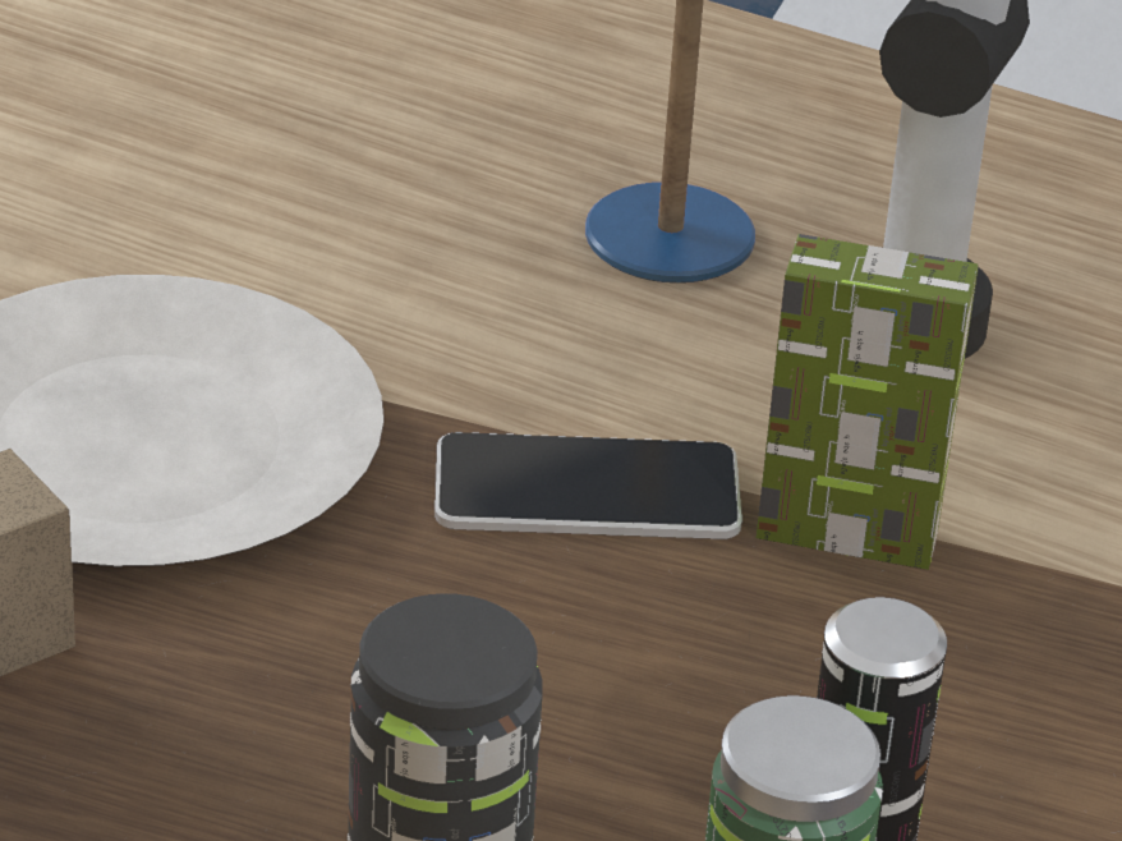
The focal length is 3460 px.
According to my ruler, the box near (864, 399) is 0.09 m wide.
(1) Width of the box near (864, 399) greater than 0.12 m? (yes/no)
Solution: no
